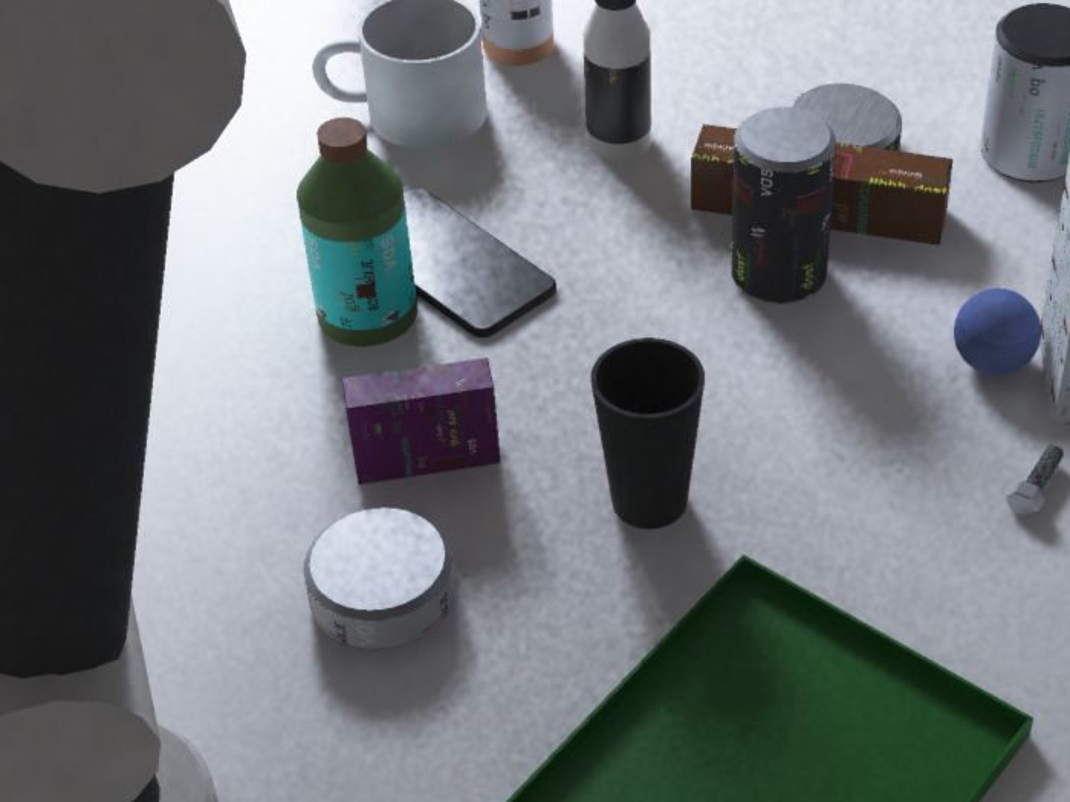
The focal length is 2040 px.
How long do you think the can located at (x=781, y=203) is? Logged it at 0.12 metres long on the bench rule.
0.12 metres
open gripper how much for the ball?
0.05 metres
